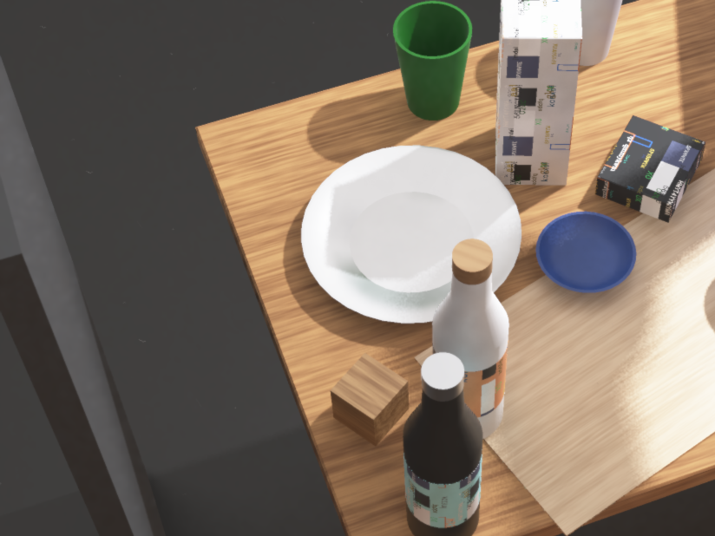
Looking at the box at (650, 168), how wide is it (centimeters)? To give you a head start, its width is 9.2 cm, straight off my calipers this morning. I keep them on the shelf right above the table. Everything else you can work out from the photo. 9.2 cm
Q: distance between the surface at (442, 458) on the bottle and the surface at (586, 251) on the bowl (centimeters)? 41.4 cm
